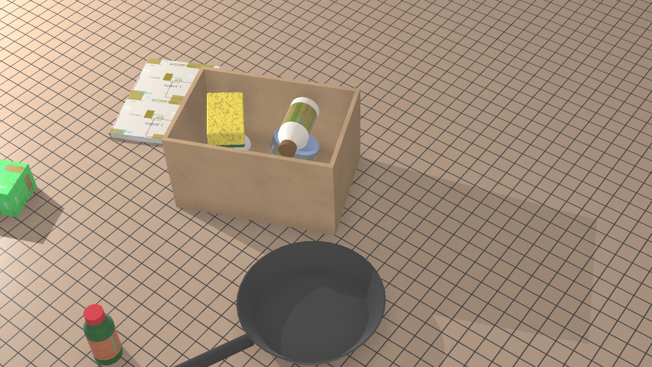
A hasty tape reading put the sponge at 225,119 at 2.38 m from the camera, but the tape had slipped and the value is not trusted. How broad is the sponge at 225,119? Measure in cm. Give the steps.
Distance ≈ 159.5 cm
Endpoints: (207, 119), (243, 119)
Size in the image = 243 − 207 = 36 px
Focal length ≈ 910 px
Actual size = distance × size in the image / focal length = 159.5 × 36 / 910 = 6.3 cm
